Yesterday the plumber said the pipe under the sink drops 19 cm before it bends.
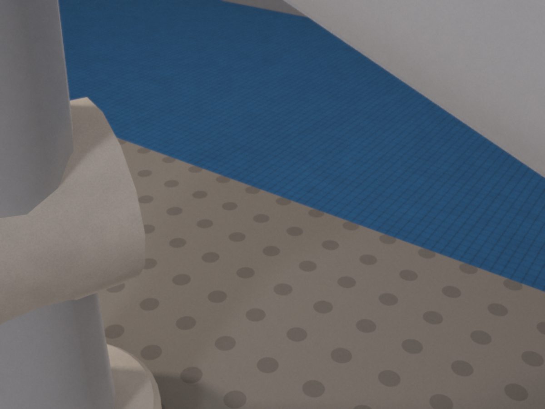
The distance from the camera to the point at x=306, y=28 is 352.3 cm.
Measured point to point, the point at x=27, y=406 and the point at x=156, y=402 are 9 cm apart.
